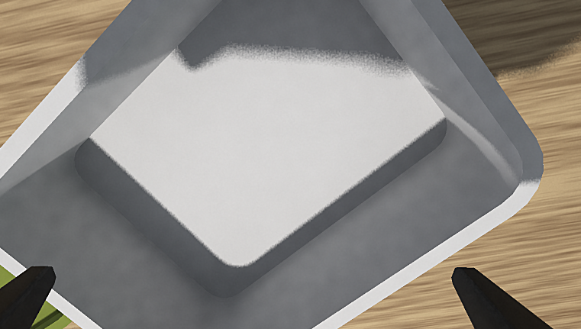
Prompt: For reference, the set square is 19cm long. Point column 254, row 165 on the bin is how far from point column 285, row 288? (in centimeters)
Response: 6.6

